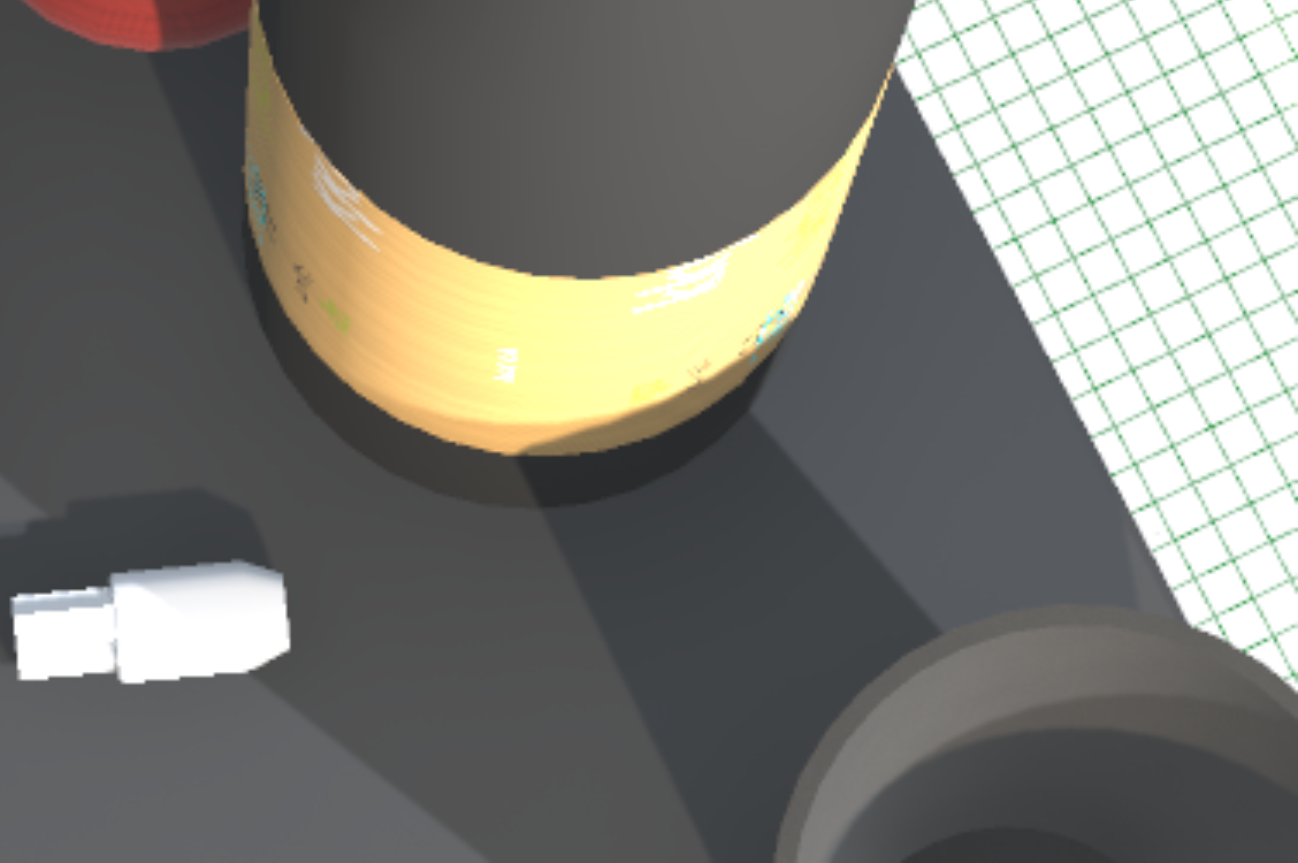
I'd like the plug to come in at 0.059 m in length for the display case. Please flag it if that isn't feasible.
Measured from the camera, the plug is 1.167 m away.
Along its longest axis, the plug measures 0.04 m.
